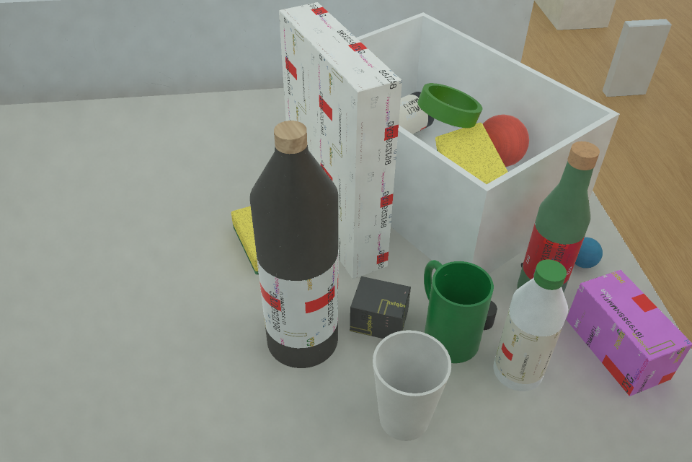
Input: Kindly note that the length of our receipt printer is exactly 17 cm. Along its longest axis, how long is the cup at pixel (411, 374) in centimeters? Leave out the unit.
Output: 11.6
